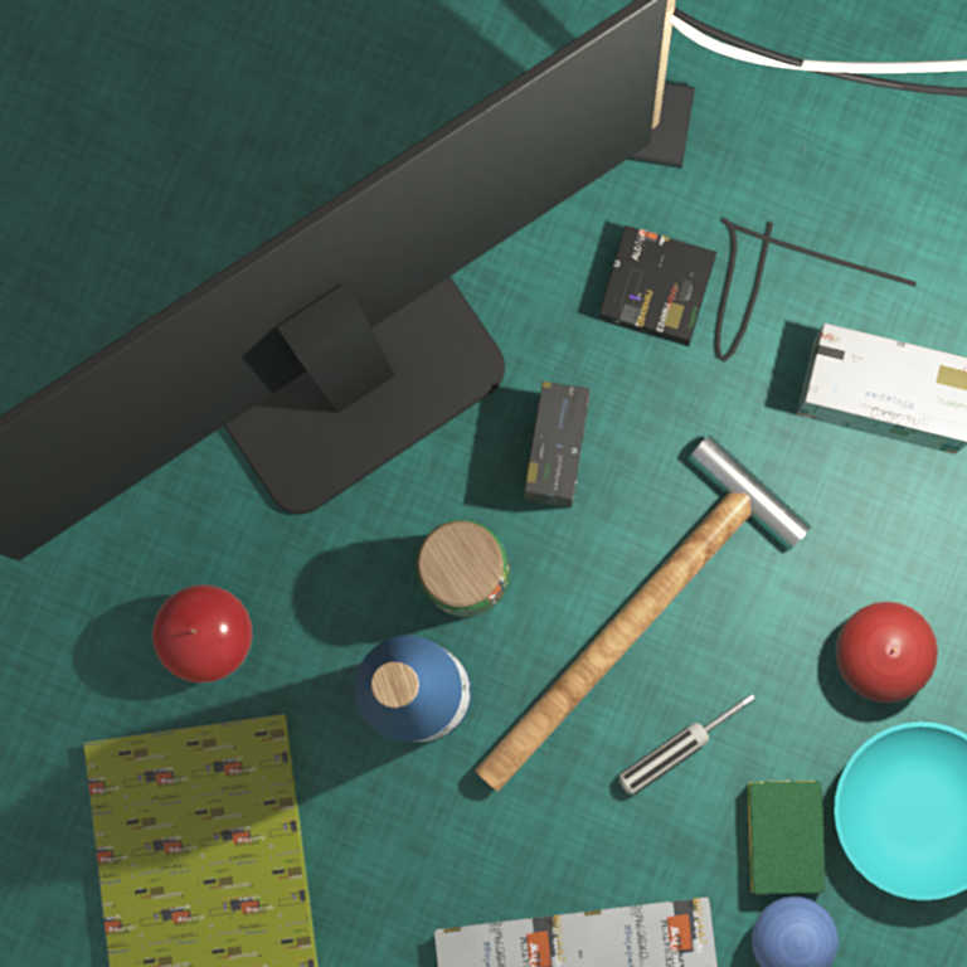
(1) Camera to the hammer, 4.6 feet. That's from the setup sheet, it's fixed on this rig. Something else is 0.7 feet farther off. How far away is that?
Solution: That comes to 5.3 feet.
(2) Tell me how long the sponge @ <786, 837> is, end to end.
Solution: 0.2 feet.
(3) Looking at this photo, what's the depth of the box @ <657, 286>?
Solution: It's 4.7 feet away.
